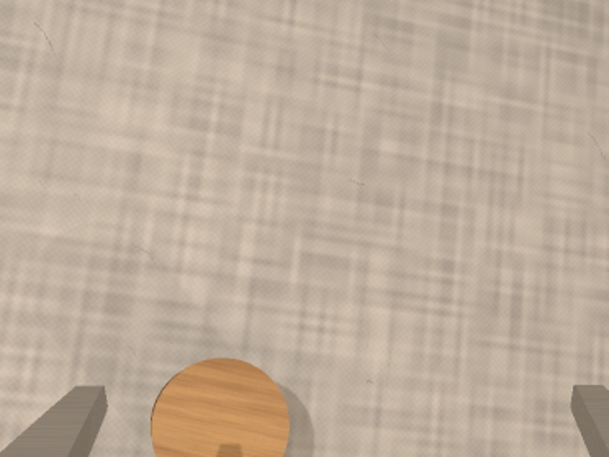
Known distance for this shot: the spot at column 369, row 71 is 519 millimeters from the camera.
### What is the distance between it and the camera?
519 millimeters.

